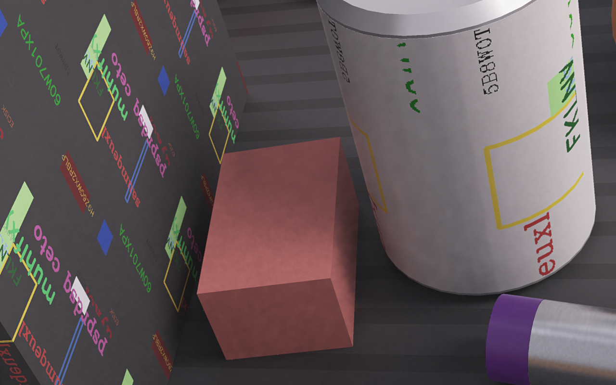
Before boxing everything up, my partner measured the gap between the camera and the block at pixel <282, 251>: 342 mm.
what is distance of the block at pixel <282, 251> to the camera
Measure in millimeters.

342 mm

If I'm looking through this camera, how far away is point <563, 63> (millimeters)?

303 mm

